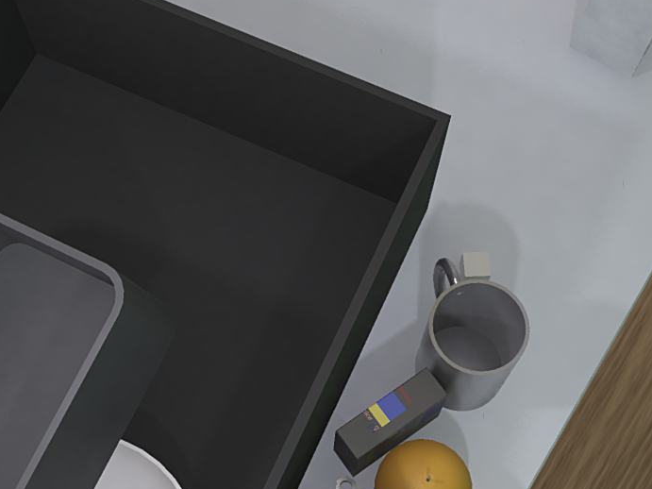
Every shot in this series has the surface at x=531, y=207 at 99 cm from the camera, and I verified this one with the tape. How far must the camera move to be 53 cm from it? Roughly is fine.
46 cm.

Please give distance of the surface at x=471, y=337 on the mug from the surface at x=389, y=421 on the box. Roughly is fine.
14 cm.

